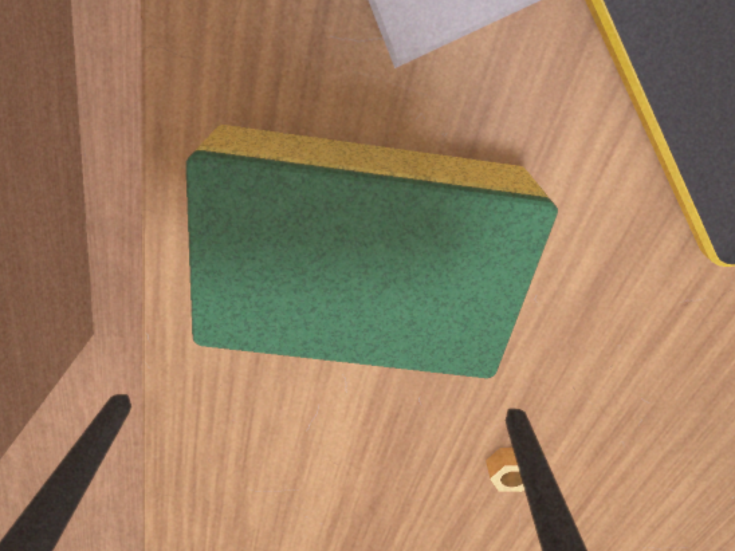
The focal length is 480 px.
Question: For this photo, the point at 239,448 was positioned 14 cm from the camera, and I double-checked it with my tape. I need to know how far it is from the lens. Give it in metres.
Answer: 0.14 m.

